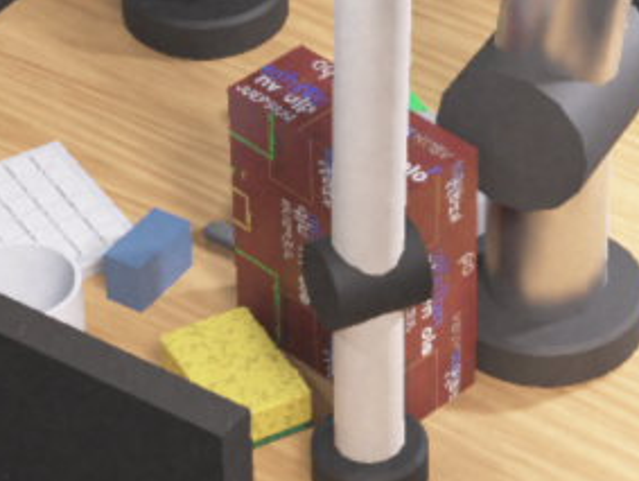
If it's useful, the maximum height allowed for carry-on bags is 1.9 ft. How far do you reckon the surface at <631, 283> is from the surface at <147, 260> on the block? 1 ft
